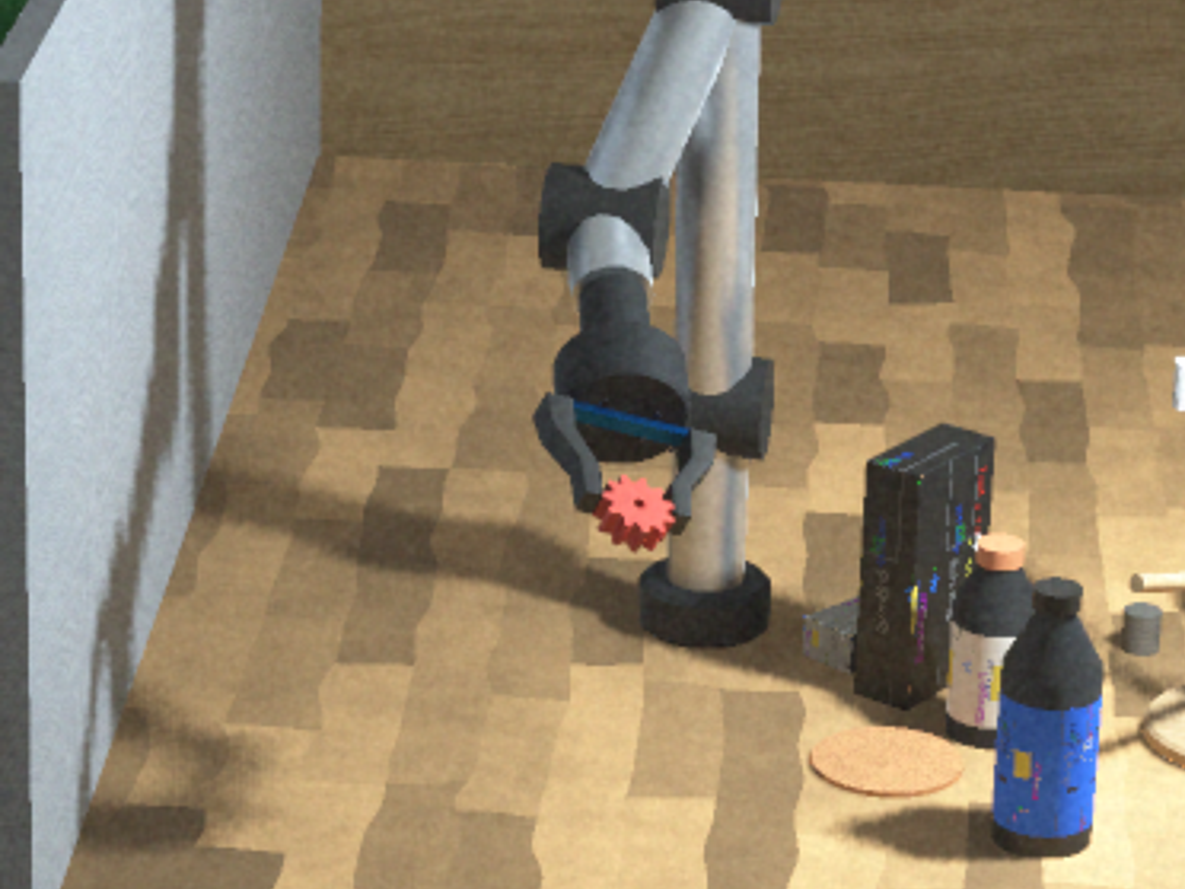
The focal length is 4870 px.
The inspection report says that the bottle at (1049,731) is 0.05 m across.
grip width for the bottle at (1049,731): 0.05 m
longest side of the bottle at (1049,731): 0.15 m
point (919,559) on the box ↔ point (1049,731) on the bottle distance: 0.19 m
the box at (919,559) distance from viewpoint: 2.61 m
